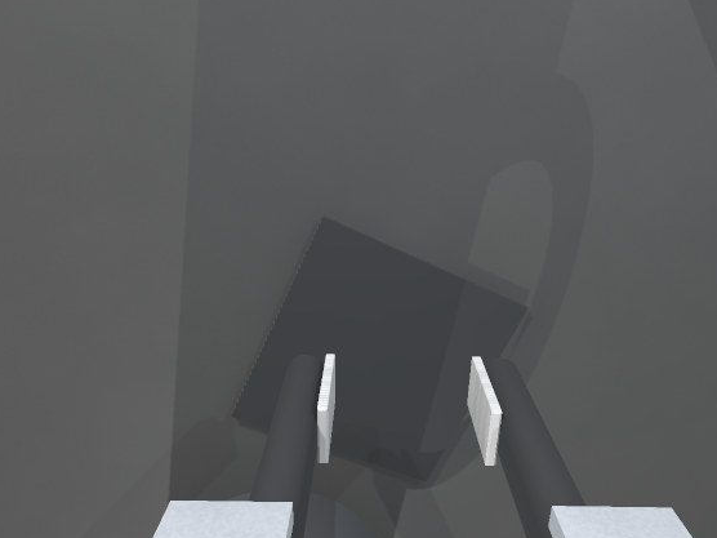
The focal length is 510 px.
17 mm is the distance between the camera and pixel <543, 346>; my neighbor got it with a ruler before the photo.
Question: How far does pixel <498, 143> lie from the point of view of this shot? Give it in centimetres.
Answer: About 15 cm.

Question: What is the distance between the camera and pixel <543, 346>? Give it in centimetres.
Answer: That 17 mm doesn't fit this picture. I'd estimate 17.3 cm.

